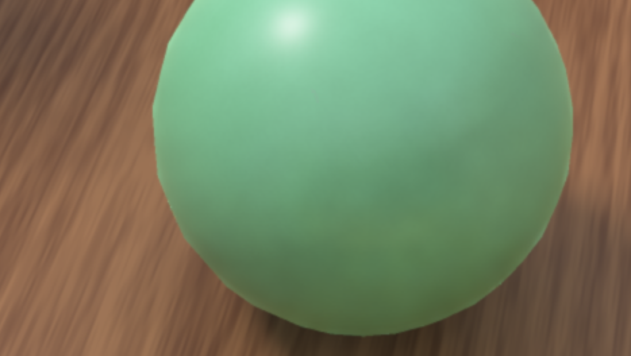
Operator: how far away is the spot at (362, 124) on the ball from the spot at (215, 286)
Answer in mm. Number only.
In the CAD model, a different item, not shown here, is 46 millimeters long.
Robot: 64
